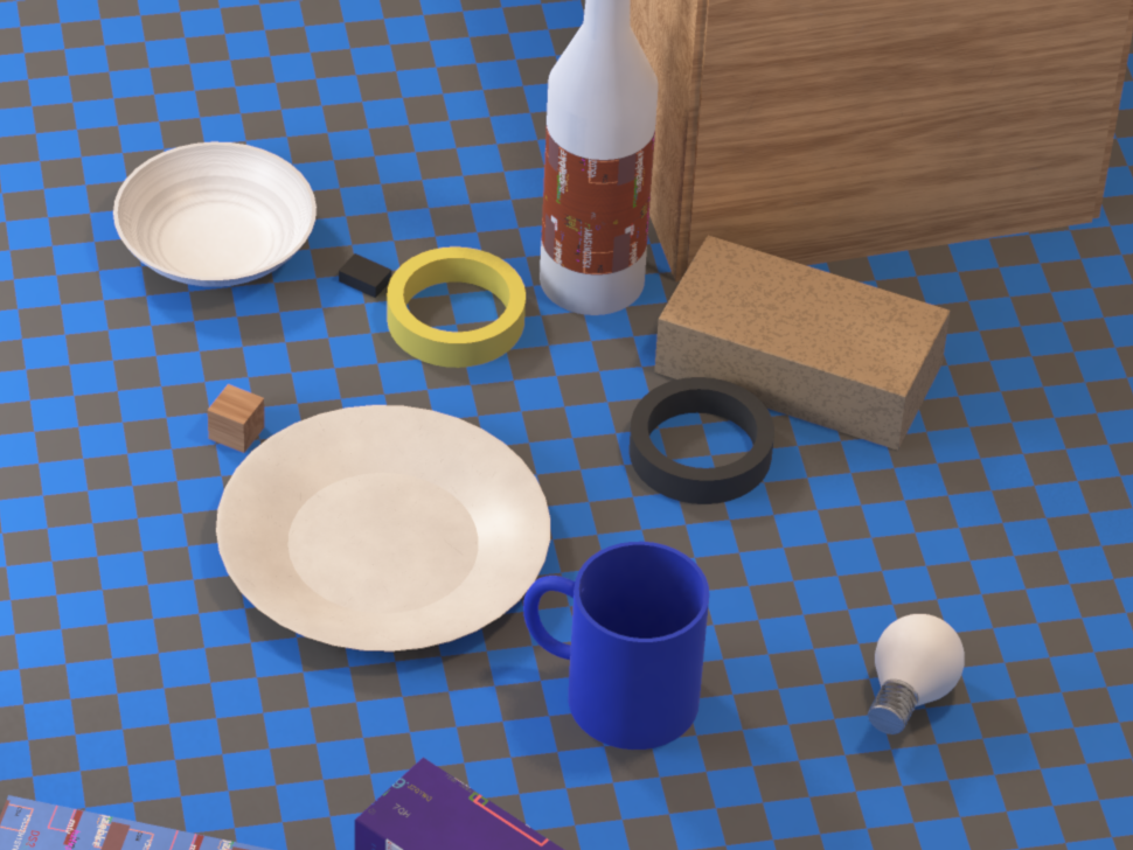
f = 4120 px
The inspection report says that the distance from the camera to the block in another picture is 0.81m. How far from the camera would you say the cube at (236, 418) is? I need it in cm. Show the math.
Real size ~ 4.0 cm
Edge pixels: (209, 407), (262, 428)
Size in the image = sqrt((262 - 209)**2 + (428 - 407)**2) = 57 px
Distance from the camera = focal length * real size / size in the image = 4120 * 4.0 / 57 = 289.1 cm
